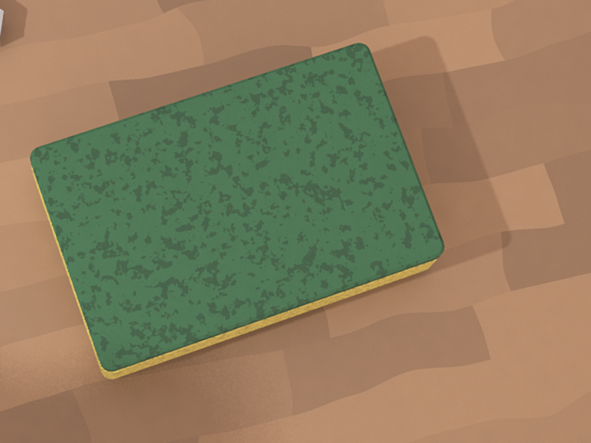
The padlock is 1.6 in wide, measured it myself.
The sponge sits 21.5 in from the camera.
